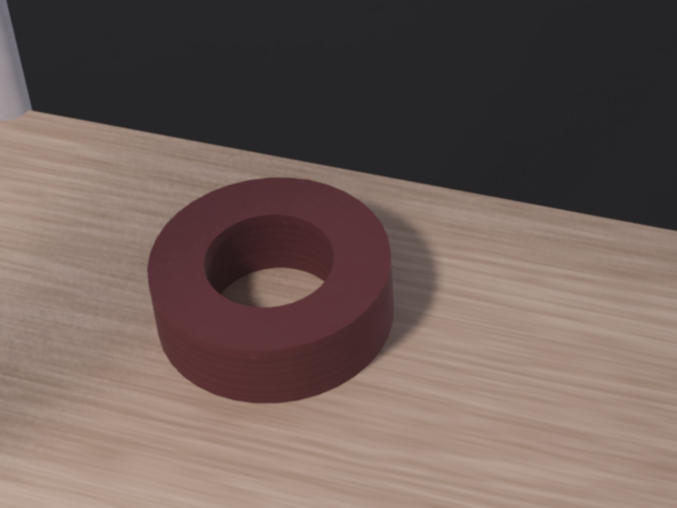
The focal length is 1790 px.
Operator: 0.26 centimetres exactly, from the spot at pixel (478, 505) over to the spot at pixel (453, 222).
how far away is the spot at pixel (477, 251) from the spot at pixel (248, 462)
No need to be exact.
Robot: Around 9 centimetres, point to point.
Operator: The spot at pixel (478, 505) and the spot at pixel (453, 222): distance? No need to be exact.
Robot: That 0.26 centimetres doesn't fit this picture. I'd estimate 9 centimetres.
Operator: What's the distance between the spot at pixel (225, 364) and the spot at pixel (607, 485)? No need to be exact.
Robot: Close to 9 centimetres.
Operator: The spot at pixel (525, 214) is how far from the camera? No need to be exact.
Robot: I'd say 47 centimetres.
